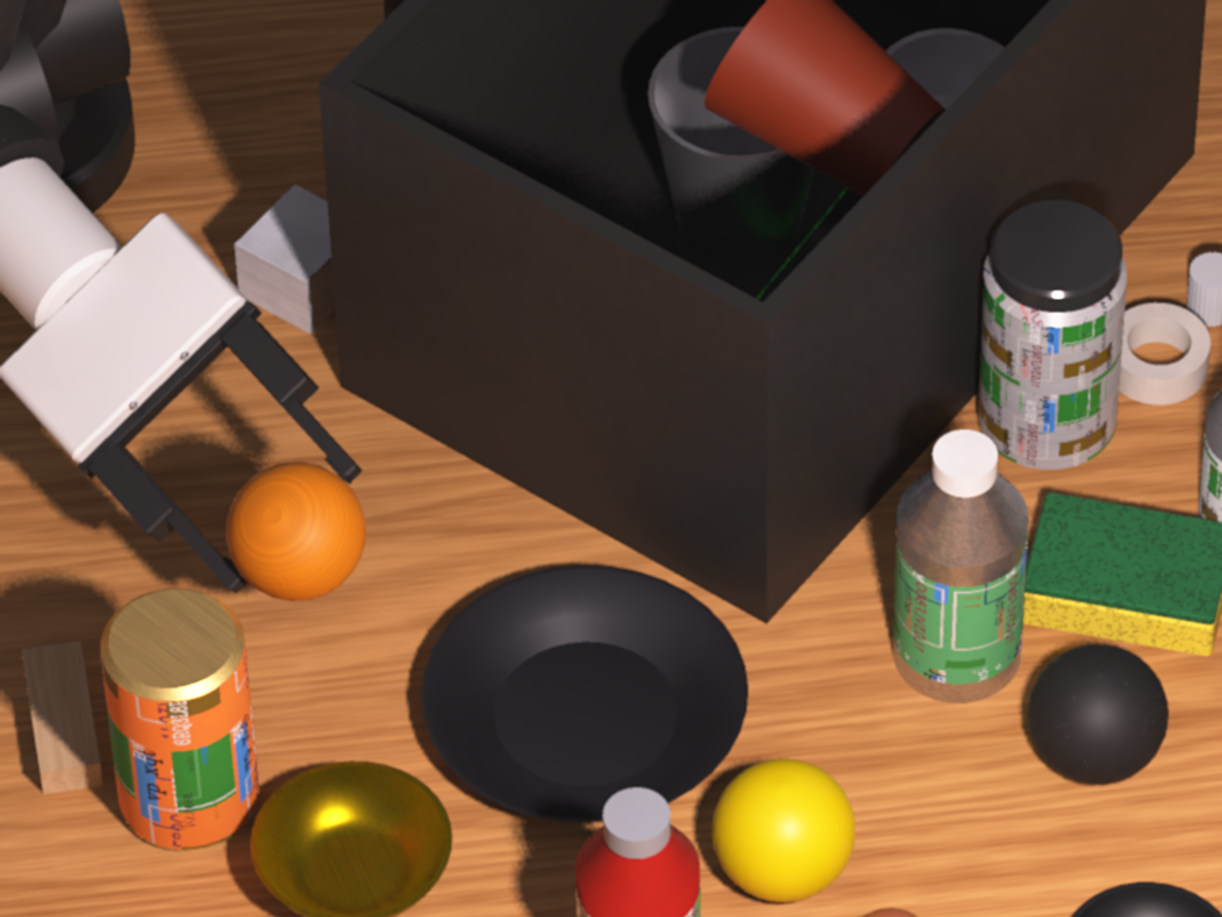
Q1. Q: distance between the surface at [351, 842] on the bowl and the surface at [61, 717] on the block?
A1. approximately 0.15 metres

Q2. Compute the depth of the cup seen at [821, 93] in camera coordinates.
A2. approximately 3.15 metres

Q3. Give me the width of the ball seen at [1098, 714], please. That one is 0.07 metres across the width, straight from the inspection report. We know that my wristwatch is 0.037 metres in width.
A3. 0.07 metres

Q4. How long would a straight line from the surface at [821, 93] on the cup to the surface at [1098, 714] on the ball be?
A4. approximately 0.37 metres

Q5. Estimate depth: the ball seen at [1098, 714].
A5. approximately 3.23 metres

